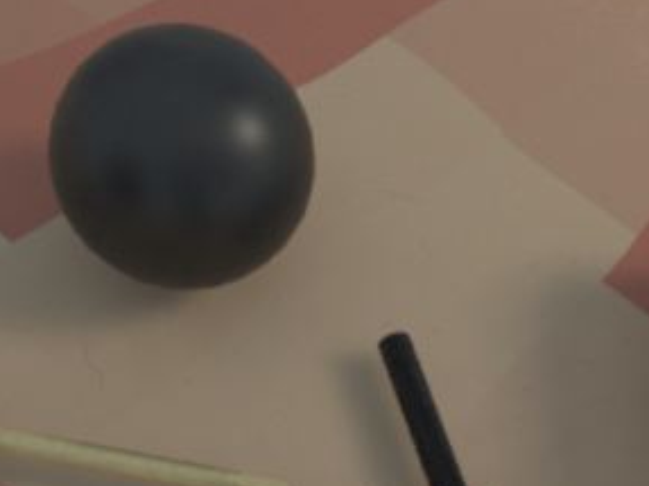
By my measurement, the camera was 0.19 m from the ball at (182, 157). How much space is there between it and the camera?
0.19 m.
